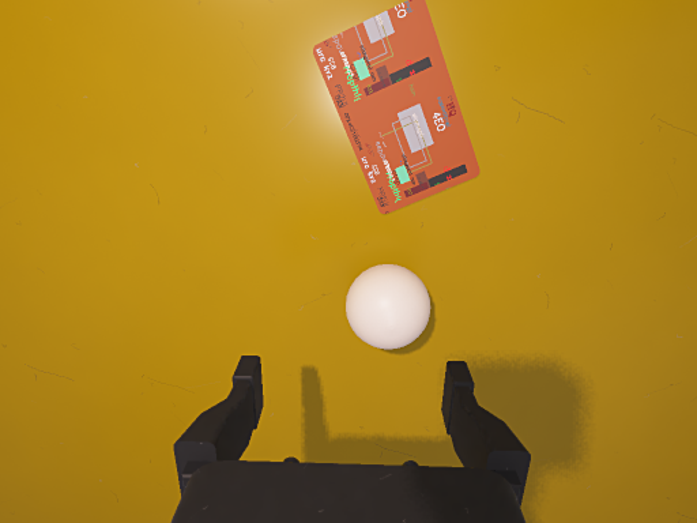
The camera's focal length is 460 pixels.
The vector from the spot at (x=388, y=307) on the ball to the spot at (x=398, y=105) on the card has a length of 9 centimetres.
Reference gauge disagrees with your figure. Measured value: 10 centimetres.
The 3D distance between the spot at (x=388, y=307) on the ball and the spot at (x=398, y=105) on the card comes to 10 centimetres.
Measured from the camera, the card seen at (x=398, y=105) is 23 centimetres away.
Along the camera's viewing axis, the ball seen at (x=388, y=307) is 22 centimetres out.
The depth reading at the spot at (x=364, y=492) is 12 centimetres.
